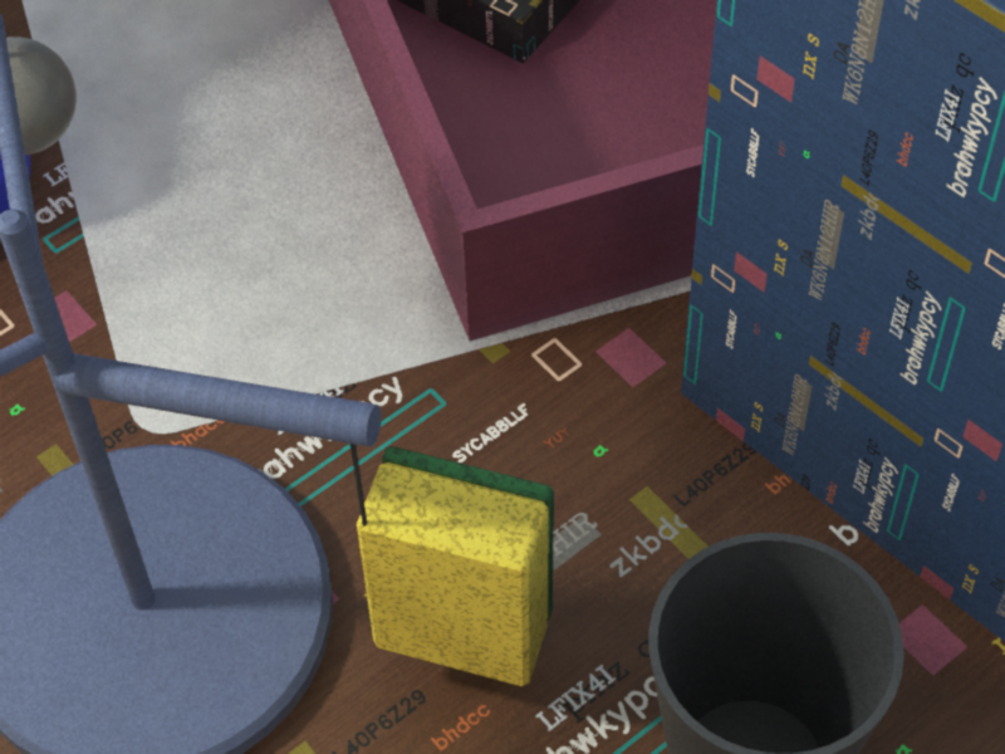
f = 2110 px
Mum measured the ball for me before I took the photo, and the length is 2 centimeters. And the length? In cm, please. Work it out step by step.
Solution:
Actual size: about 2.0 cm (from the question)
So the length is 2.0 cm.
